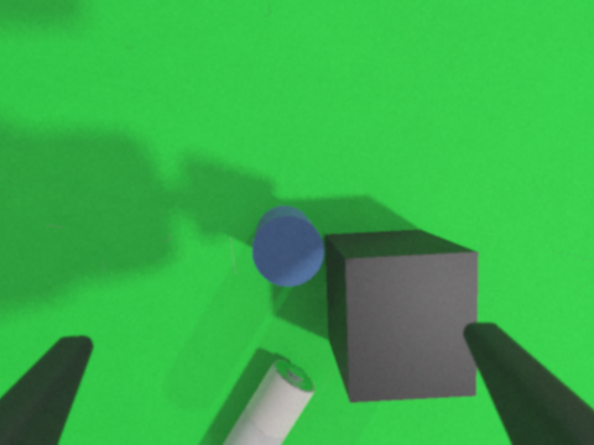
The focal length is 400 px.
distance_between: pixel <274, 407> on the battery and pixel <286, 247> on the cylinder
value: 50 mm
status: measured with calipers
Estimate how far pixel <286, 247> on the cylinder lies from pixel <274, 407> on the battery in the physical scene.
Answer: 50 mm
